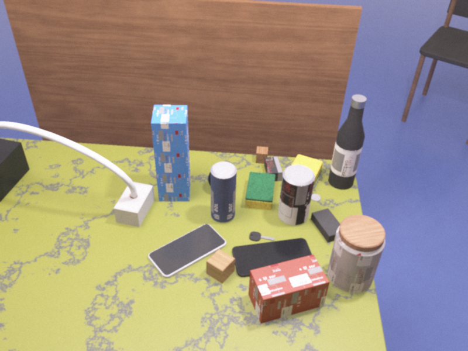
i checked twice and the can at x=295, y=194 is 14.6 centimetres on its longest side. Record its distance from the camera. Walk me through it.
Real span = 14.6 cm (your figure)
Opposite edges: (292, 225), (299, 165)
Span in the image = √((299 - 292)² + (225 - 165)²) = 60 px
Focal length ≈ 490 px
Depth = focal length × real span / span in the image = 490 × 14.6 / 60 = 119.2 cm
